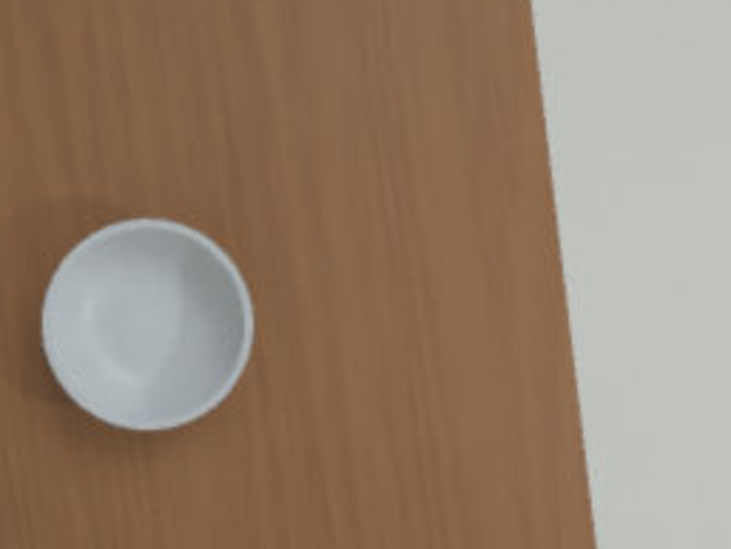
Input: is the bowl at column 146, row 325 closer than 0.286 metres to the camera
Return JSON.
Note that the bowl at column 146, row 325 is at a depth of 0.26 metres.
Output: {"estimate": true}
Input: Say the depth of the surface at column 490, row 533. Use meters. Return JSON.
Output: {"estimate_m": 0.29}
